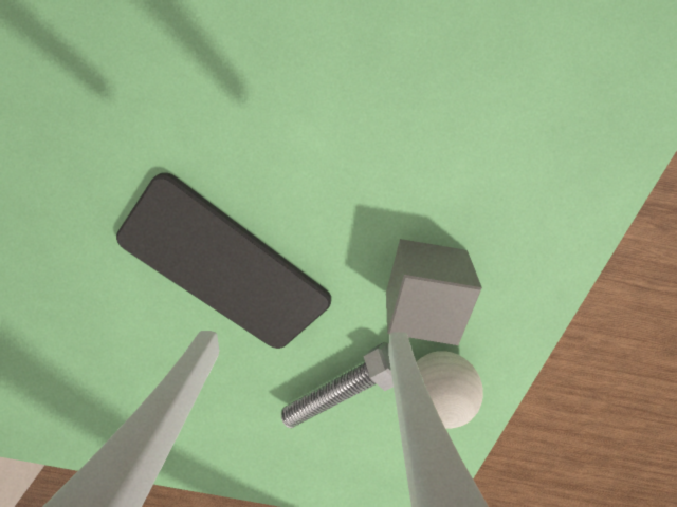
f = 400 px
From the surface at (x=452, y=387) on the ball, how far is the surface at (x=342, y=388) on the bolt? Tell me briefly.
About 91 mm.
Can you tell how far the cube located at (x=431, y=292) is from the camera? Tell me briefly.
That's 244 mm.
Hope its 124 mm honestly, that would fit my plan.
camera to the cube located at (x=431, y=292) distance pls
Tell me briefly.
I'd say 244 mm.
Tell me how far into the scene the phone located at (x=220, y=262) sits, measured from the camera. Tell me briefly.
293 mm, roughly.
